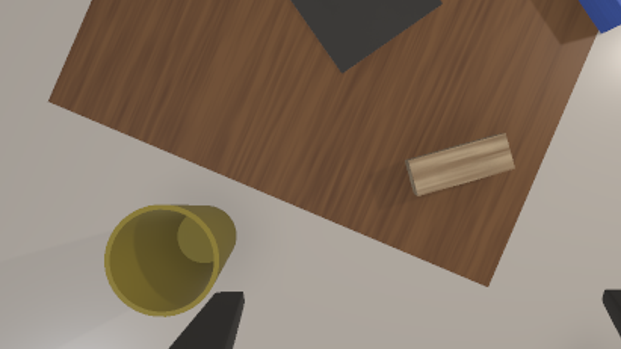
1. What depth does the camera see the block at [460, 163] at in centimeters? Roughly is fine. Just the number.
36
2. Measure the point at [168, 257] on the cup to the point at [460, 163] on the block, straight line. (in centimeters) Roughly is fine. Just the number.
22
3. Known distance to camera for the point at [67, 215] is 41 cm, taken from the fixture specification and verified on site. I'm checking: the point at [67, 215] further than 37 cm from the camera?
Yes
